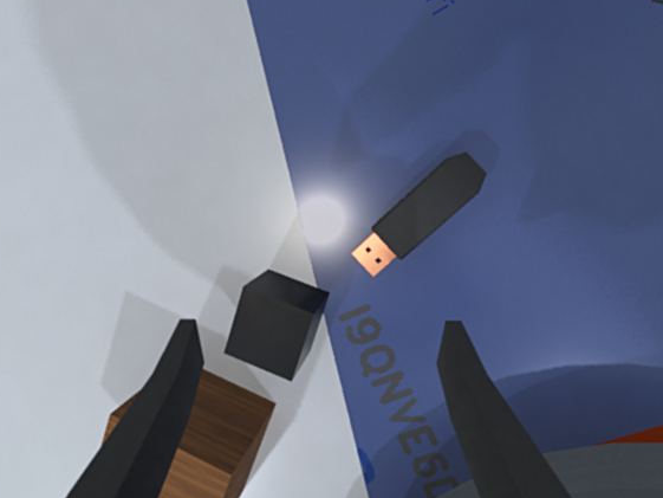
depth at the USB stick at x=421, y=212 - 16 cm
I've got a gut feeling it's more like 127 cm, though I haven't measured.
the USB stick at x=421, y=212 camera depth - 16 cm
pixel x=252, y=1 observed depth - 17 cm
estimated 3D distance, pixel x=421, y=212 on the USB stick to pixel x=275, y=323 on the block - 6 cm
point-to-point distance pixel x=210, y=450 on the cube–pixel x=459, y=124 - 14 cm
